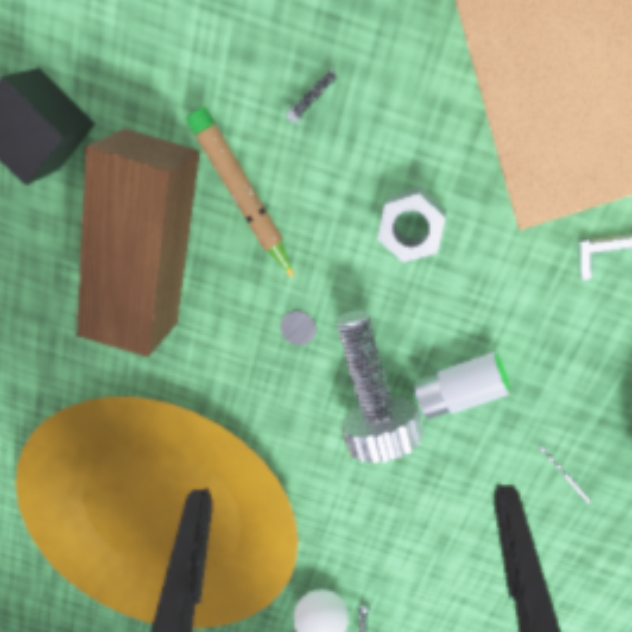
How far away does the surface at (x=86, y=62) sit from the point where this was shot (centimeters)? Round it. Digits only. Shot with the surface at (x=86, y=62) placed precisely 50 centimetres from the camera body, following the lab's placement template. 50
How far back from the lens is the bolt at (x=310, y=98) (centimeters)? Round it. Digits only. 47
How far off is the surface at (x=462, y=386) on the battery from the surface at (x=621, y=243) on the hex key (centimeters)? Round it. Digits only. 13
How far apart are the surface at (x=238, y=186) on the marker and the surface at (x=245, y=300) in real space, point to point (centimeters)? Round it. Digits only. 8
